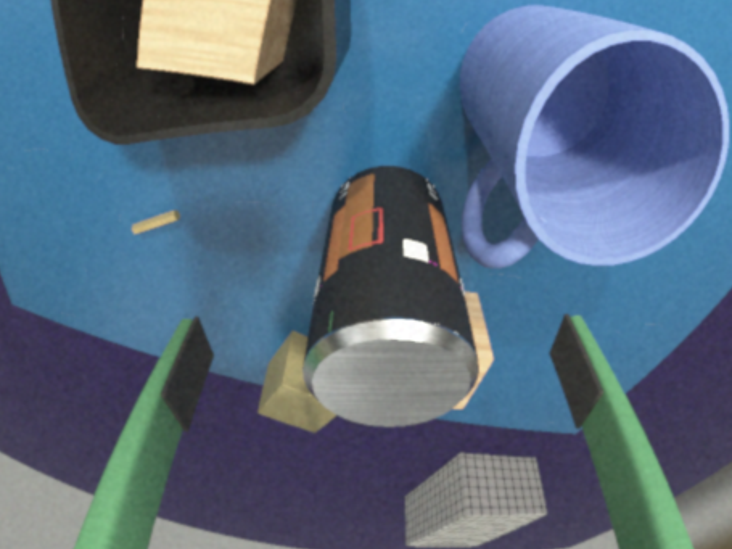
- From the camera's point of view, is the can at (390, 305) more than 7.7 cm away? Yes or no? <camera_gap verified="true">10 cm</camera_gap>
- Yes.
